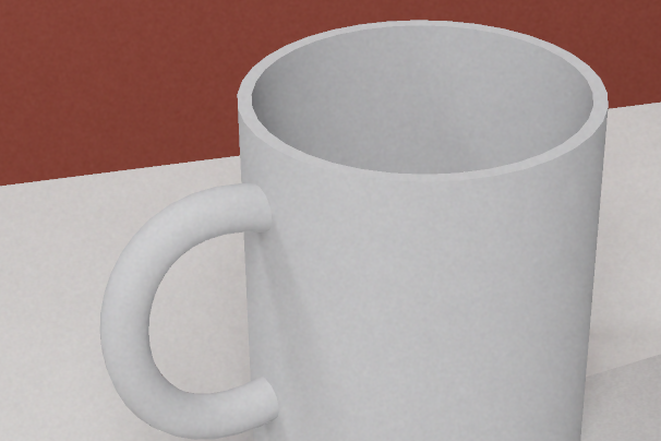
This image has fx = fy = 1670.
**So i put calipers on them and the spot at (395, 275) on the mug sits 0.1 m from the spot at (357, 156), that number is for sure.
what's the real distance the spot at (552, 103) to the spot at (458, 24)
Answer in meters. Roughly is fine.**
0.04 m

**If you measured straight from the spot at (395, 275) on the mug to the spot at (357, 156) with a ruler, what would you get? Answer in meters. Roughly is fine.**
0.1 m

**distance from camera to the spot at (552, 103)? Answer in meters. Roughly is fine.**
0.52 m

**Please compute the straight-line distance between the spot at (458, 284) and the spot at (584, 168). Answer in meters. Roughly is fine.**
0.05 m

